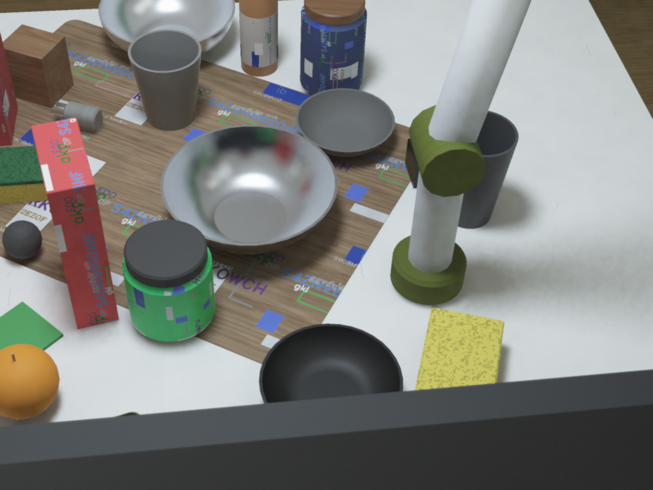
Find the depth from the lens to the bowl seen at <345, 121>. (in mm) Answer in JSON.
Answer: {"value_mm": 1234}
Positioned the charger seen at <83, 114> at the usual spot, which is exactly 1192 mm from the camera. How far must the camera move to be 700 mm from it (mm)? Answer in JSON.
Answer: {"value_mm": 492}
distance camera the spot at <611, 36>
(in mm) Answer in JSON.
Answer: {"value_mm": 3004}
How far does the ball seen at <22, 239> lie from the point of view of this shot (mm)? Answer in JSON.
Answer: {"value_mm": 1042}
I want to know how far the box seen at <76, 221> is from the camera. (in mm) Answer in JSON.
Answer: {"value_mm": 906}
